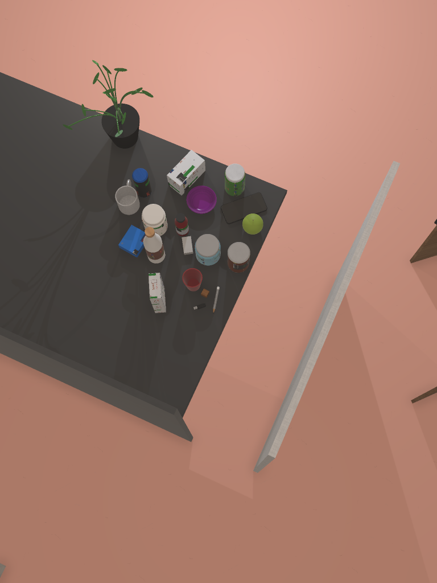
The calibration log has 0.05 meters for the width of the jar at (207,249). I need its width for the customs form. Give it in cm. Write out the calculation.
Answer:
Actual size ≈ 5.0 cm (your figure)
There's nothing to calculate: the width is 5.0 cm.
